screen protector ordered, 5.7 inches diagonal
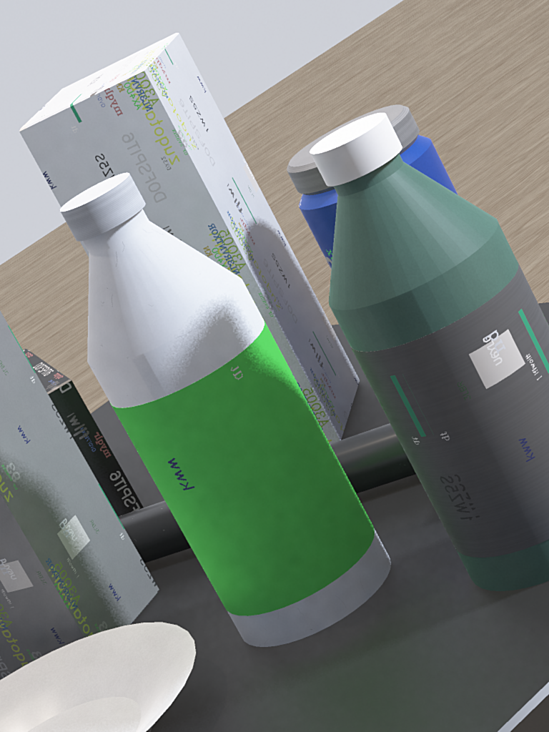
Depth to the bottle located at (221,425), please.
29.9 inches
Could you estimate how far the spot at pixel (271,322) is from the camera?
37.5 inches
